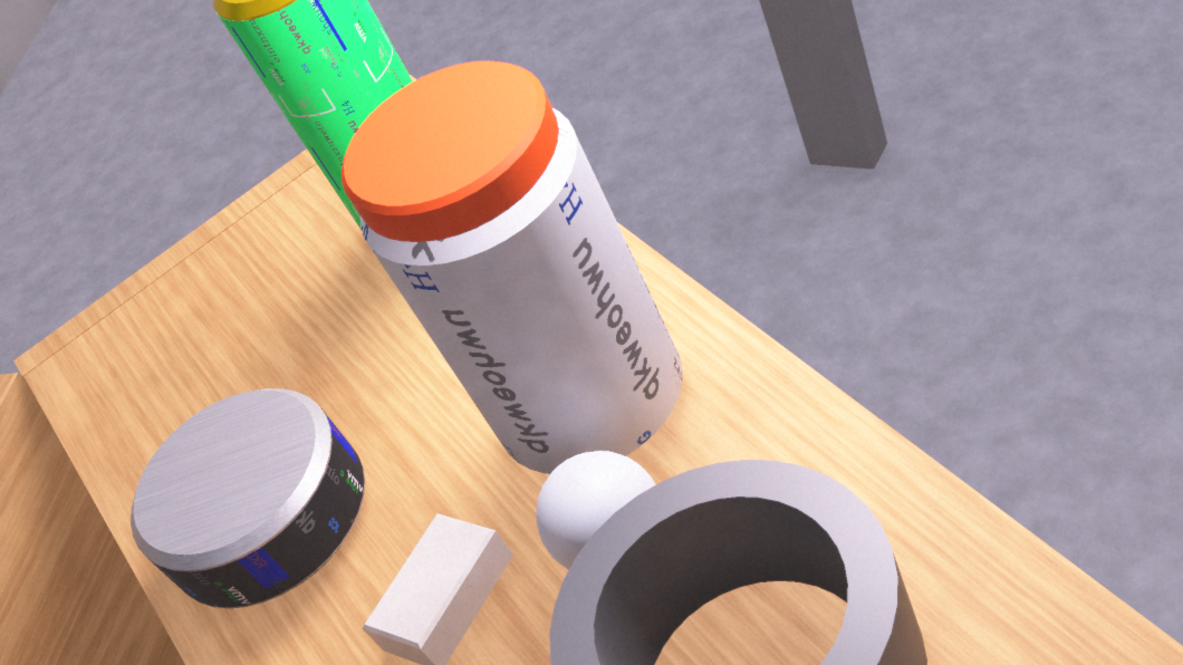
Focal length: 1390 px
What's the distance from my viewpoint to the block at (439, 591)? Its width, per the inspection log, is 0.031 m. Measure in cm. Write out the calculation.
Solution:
True size ≈ 3.1 cm (given)
Endpoints: (402, 567), (476, 613)
Size in pixels = √((476 − 402)² + (613 − 567)²) = 87 px
Depth = focal length × true size / size in pixels = 1390 × 3.1 / 87 = 49.5 cm
